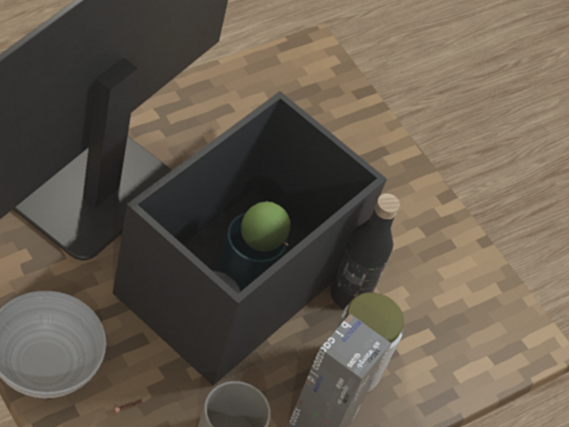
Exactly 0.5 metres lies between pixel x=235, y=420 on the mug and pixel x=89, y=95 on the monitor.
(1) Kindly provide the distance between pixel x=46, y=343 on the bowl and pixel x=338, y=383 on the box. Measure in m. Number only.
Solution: 0.4
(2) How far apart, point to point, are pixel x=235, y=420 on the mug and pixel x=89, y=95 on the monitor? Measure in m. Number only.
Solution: 0.5
